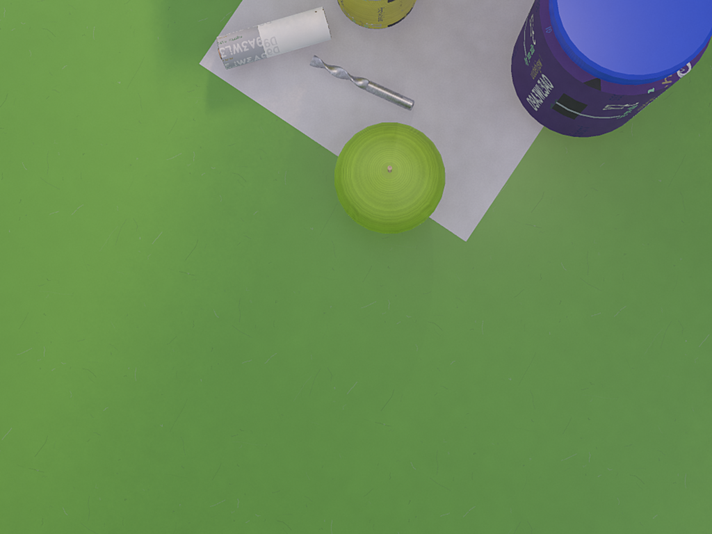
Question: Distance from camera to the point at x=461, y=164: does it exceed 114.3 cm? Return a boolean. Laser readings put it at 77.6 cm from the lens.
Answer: False

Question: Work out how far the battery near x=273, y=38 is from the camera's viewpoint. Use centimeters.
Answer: The depth is 76 cm.

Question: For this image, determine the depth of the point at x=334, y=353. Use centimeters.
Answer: Depth: 77.2 cm.

